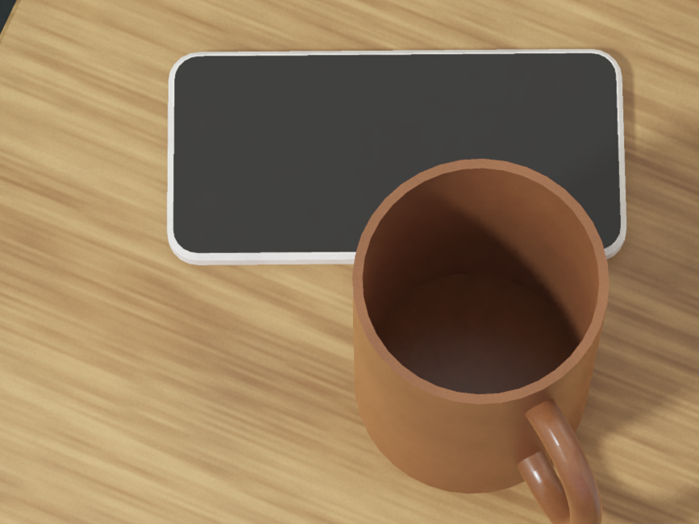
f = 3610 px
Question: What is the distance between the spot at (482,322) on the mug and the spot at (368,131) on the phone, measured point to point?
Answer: 76 mm

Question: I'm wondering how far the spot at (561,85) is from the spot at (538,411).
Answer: 163 mm

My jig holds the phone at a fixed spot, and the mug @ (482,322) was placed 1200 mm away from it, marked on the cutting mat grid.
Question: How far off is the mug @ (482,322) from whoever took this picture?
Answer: 1200 mm

